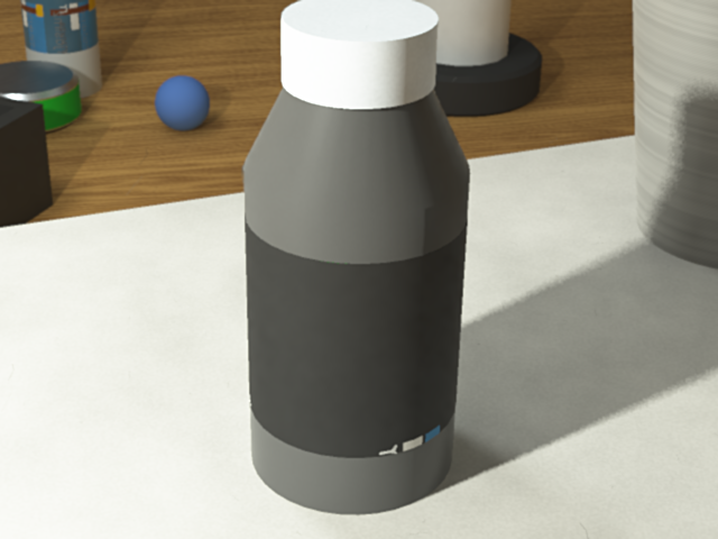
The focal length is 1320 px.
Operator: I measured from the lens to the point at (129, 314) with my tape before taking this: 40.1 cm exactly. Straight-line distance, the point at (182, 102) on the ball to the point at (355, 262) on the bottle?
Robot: about 88.7 cm
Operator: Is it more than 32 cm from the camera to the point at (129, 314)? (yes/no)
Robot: yes
